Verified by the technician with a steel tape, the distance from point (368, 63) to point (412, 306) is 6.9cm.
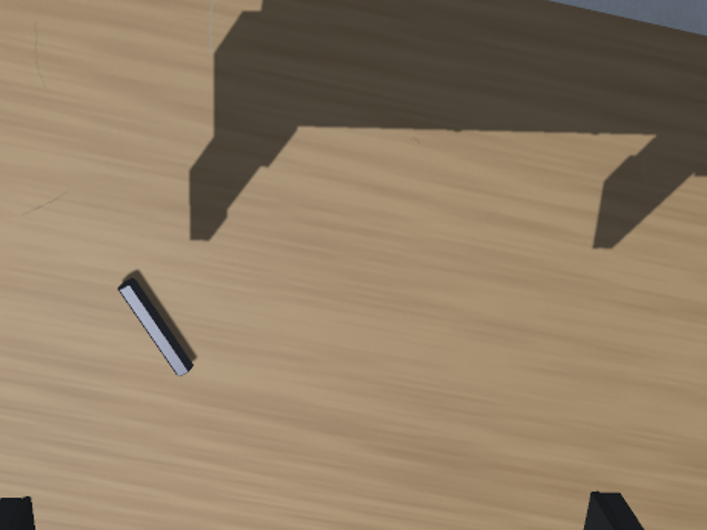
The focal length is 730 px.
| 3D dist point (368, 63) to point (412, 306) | 6.9cm. |
